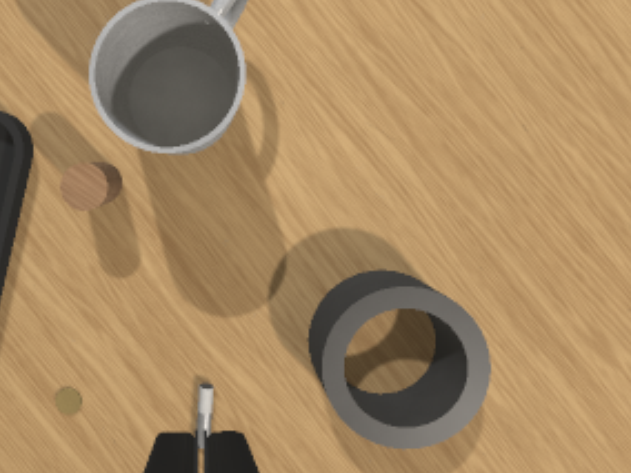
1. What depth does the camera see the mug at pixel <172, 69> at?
13.8 in.
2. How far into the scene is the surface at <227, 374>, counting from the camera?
15.5 in.
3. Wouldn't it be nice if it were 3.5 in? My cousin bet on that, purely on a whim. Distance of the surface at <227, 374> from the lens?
15.5 in.
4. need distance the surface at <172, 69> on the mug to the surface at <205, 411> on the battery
9.6 in.
